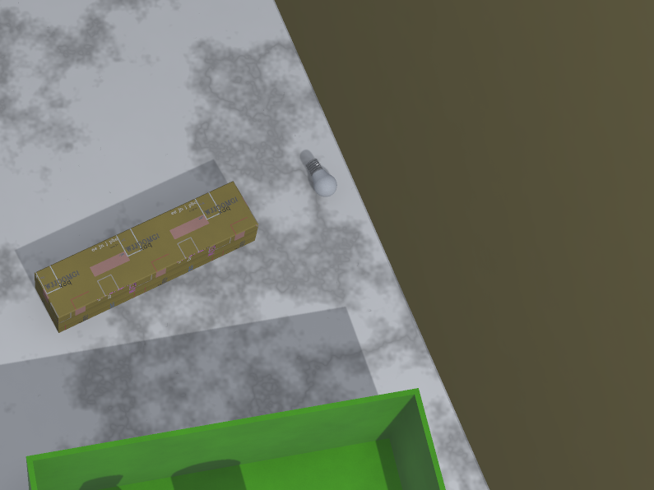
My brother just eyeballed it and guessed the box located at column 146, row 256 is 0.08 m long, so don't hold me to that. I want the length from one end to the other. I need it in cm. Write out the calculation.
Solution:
Distance ~ 145.5 cm
Endpoints: (43, 304), (248, 207)
Apparent span = sqrt((248 - 43)**2 + (304 - 207)**2) = 227 px
Focal length ~ 1750 px
Actual span = distance * apparent span / focal length = 145.5 * 227 / 1750 = 18.9 cm
